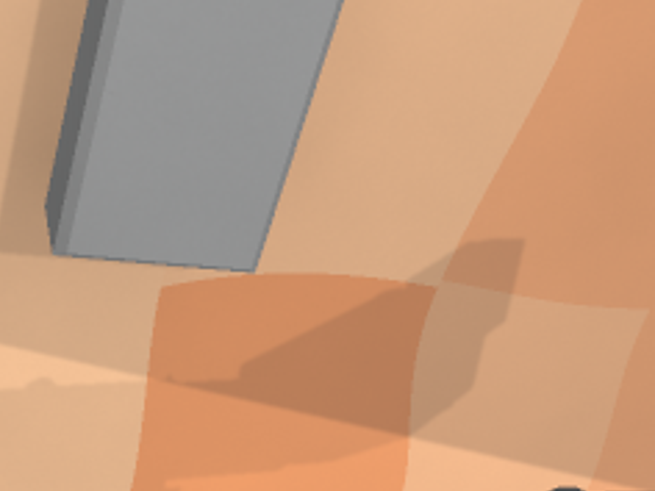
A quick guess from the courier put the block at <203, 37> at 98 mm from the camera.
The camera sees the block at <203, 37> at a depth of 123 mm.
